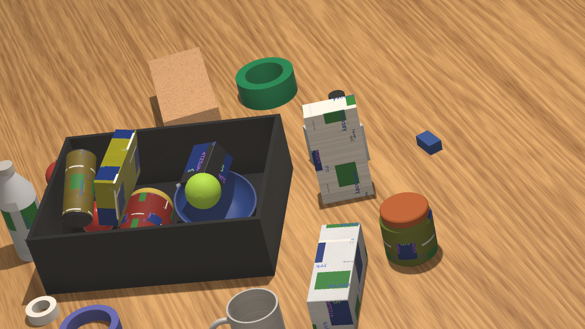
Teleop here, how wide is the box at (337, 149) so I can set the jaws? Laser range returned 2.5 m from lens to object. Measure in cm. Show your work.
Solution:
Distance ≈ 250.0 cm (your figure)
Opposite edges: (312, 154), (363, 144)
Size in the image = √((363 - 312)² + (154 - 144)²) = 52 px
Focal length ≈ 1460 px
Physical size = distance × size in the image / focal length = 250.0 × 52 / 1460 = 8.9 cm
